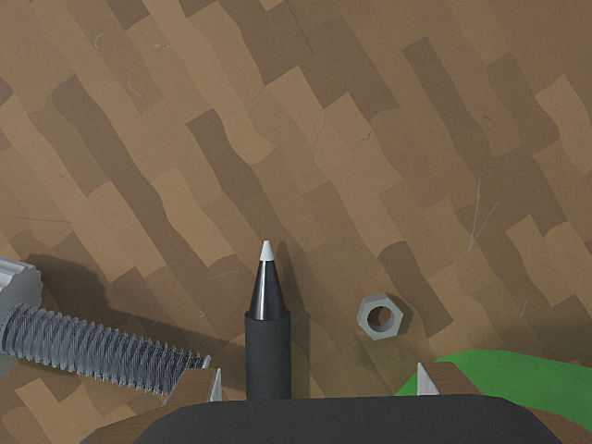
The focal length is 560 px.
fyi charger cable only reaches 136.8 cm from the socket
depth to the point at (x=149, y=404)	23.9 cm
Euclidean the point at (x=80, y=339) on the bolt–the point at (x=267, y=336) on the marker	6.9 cm
